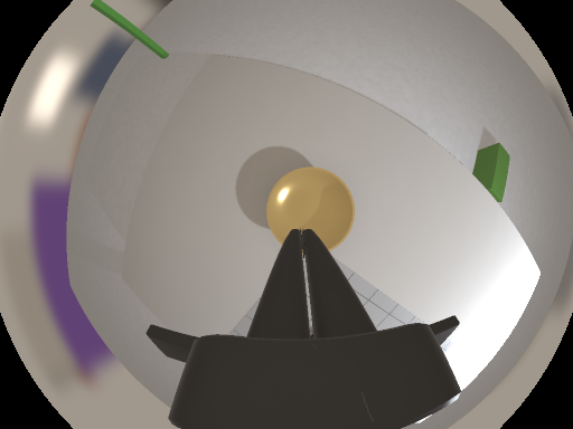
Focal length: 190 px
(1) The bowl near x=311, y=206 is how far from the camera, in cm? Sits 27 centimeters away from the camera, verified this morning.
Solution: 27 cm
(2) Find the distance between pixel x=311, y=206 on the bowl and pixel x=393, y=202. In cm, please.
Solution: 12.6 cm
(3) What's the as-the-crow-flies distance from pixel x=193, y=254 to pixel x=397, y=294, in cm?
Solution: 36.9 cm
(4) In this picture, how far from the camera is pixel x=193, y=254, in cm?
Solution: 31.7 cm
